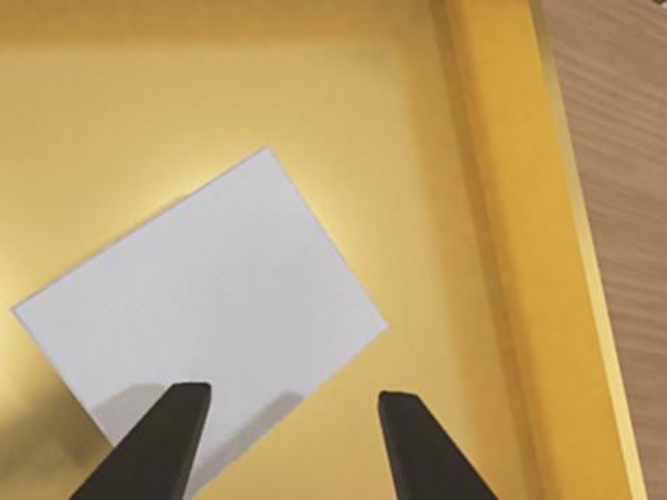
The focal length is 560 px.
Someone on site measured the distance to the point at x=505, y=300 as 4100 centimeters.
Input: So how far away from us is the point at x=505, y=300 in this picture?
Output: Roughly 22 centimeters. The 4100 centimeters figure must have the wrong number or unit.
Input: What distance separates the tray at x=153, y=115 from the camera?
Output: Somewhere near 18 centimeters.
